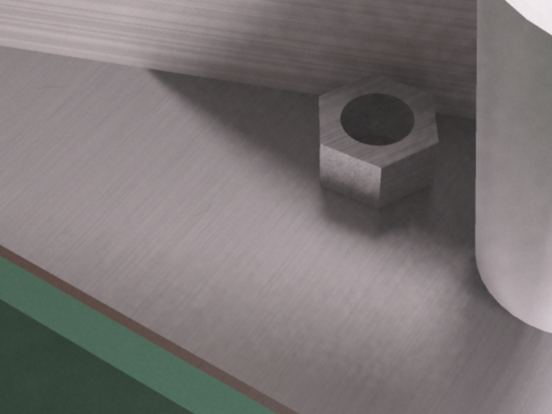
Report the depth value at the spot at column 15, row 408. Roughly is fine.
about 100 centimetres
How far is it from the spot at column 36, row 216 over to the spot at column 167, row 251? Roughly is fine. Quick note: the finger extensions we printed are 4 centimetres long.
about 4 centimetres
